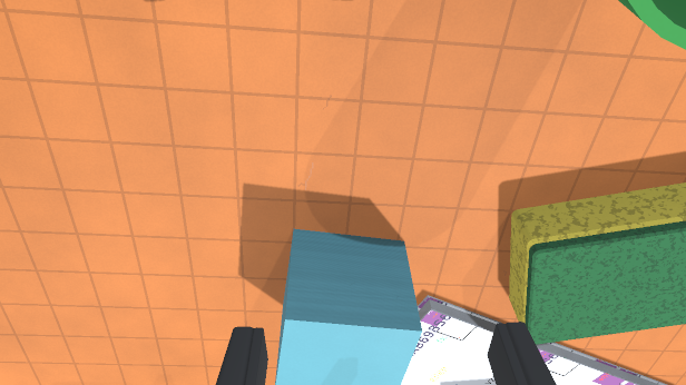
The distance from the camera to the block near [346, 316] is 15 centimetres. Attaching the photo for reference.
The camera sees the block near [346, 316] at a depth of 15 centimetres.
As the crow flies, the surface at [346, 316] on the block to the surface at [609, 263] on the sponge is 9.2 centimetres.
